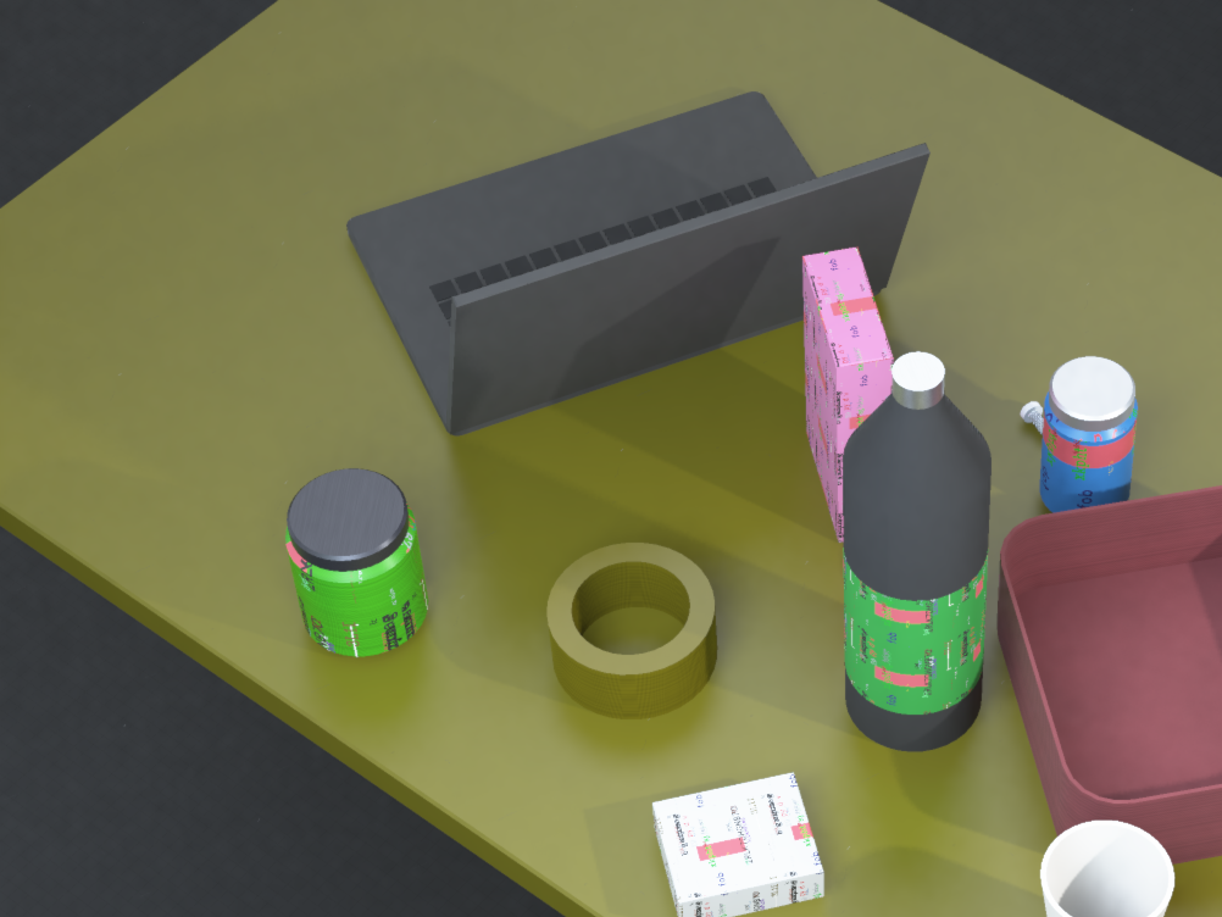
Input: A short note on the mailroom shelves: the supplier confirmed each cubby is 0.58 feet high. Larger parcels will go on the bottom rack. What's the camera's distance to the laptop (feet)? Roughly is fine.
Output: 7
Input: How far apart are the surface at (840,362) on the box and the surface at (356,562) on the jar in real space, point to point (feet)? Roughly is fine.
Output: 1
